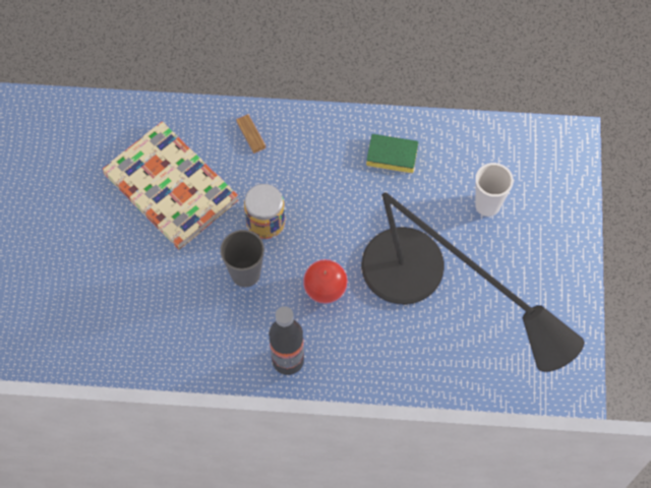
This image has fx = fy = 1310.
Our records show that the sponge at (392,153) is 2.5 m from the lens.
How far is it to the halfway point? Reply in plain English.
That would be 1.25 m.
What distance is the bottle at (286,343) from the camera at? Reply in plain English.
The camera is separated from the bottle at (286,343) by 2.21 m.
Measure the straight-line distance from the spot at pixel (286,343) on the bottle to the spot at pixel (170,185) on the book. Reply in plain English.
As the crow flies, the spot at pixel (286,343) on the bottle to the spot at pixel (170,185) on the book is 0.45 m.
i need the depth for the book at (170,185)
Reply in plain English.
Relative to the camera, the book at (170,185) sits at a depth of 2.47 m.
